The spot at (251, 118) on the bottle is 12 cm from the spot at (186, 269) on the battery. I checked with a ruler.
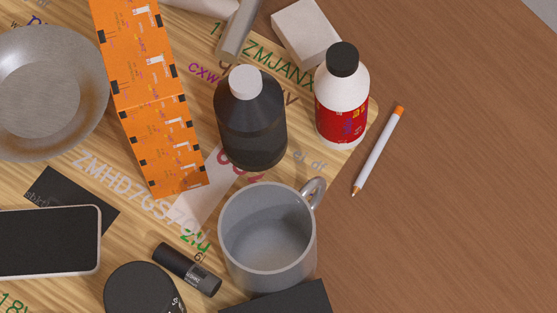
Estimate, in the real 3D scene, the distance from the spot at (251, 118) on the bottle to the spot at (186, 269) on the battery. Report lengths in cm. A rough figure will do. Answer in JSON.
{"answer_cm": 12}
